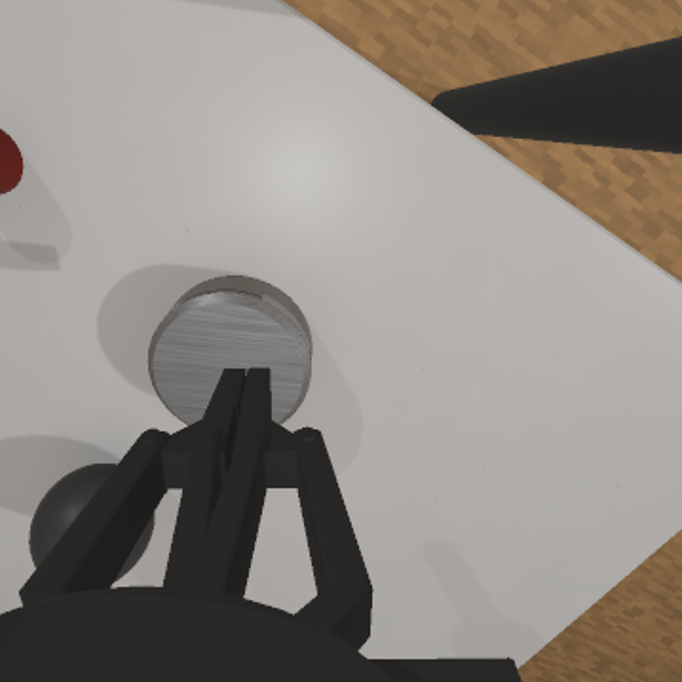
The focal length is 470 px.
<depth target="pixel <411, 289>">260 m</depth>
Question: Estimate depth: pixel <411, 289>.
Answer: 260 m can't be right. It looks like about 261 mm.

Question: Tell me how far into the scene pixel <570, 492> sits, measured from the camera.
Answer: 329 mm

